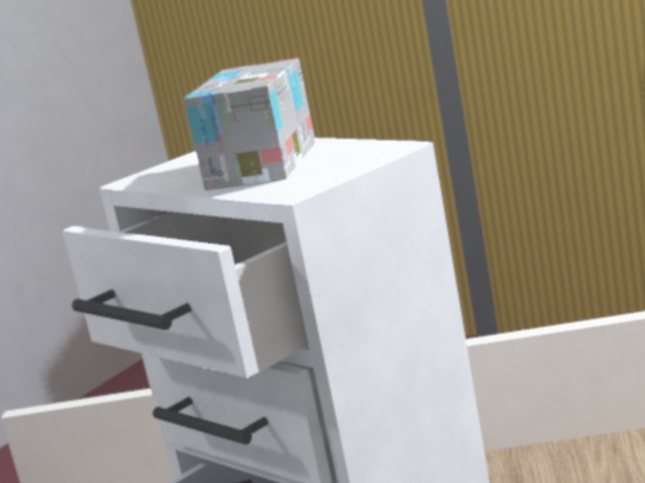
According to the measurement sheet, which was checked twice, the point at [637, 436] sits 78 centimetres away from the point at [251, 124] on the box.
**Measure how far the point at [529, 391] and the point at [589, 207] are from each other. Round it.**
Approx. 231 centimetres.

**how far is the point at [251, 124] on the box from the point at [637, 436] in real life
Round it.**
78 centimetres.

